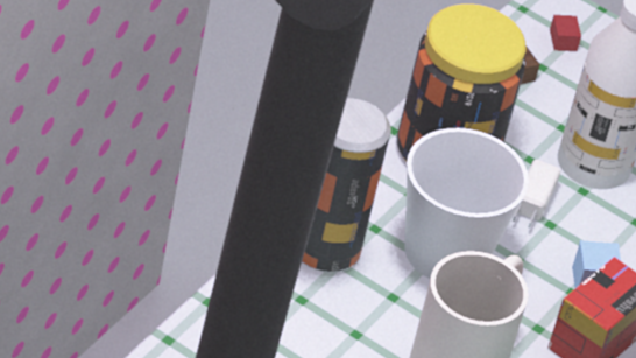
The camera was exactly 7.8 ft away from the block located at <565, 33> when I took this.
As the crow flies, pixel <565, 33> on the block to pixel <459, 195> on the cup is 0.8 ft.
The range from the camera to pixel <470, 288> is 6.9 ft.
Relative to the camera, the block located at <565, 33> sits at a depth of 7.8 ft.
